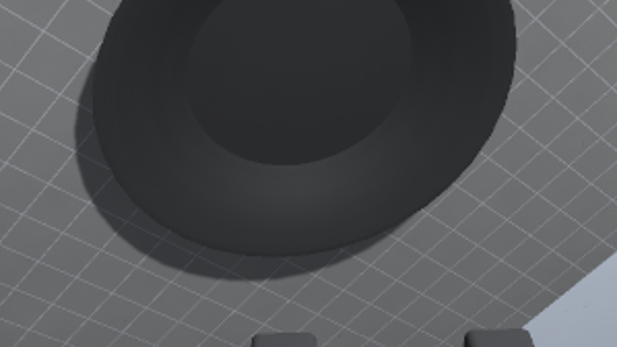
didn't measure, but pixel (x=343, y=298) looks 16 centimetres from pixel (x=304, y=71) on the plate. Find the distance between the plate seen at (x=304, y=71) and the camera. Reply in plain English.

Roughly 31 centimetres from the viewpoint.

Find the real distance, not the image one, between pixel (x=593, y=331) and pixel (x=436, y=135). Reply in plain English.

About 19 centimetres apart.

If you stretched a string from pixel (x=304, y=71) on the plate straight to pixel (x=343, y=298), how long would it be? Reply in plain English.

13 centimetres

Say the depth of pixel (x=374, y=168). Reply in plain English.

Roughly 34 centimetres from the viewpoint.

